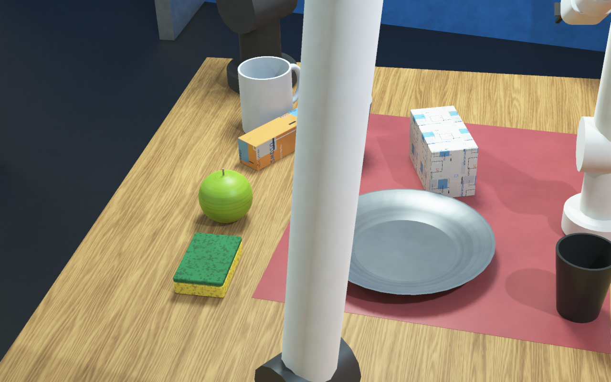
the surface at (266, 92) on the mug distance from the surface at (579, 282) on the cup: 58 cm.
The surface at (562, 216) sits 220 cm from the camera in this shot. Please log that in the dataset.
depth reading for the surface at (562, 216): 220 cm.
